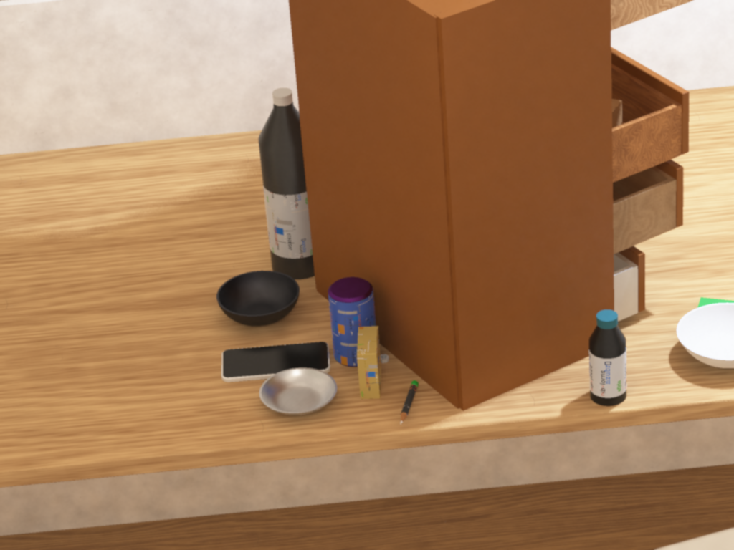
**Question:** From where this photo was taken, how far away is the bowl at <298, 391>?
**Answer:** Approximately 3.35 m

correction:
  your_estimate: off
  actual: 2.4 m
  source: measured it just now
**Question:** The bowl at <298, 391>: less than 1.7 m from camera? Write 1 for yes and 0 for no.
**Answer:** 0

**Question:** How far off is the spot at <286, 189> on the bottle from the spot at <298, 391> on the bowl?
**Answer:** Approximately 0.25 m

